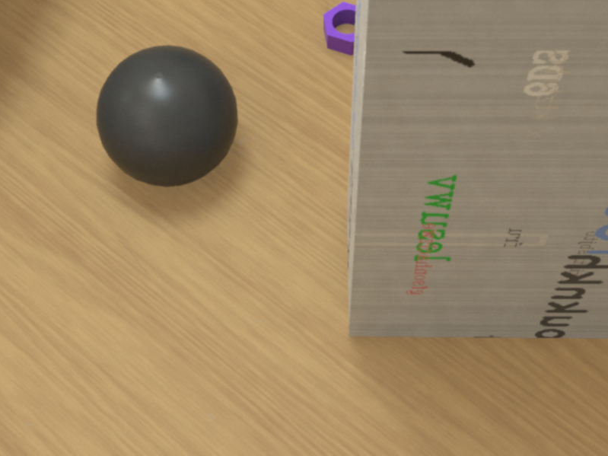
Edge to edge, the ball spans 36 millimeters.
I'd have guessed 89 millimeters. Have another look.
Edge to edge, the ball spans 36 millimeters.
